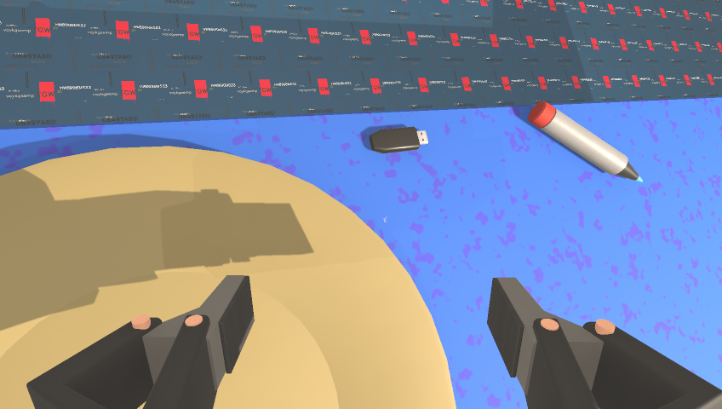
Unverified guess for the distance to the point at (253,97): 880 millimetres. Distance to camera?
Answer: 1045 millimetres
